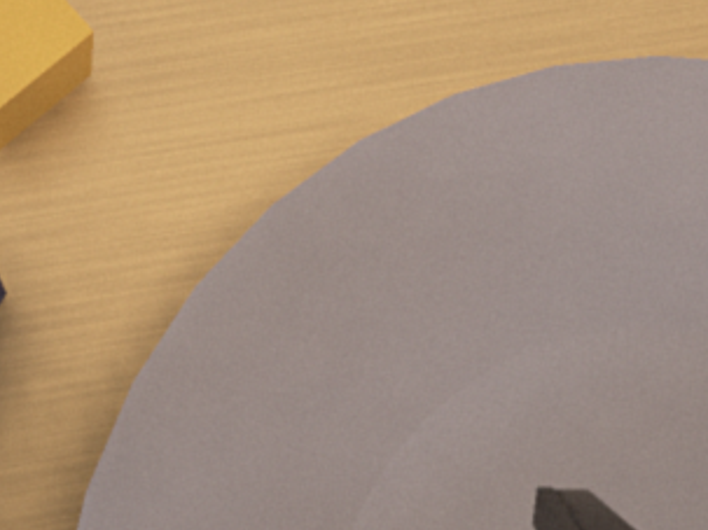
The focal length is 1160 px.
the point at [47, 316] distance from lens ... 207mm
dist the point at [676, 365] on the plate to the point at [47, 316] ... 117mm
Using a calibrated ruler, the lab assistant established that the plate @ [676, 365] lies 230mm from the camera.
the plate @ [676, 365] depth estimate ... 230mm
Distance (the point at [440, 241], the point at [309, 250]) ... 25mm
